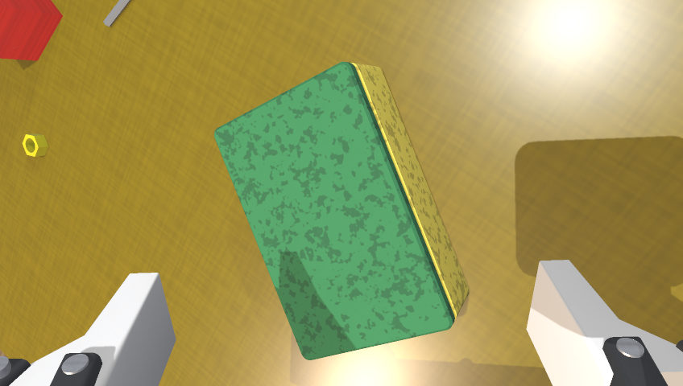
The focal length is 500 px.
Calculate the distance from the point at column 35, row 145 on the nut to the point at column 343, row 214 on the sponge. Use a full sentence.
The 3D distance between the point at column 35, row 145 on the nut and the point at column 343, row 214 on the sponge comes to 22.1 cm.
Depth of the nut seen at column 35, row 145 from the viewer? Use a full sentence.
The camera sees the nut seen at column 35, row 145 at a depth of 30.6 cm.
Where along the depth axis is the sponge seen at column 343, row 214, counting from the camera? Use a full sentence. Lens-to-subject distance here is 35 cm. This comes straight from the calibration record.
The range from the camera to the sponge seen at column 343, row 214 is 35 cm.
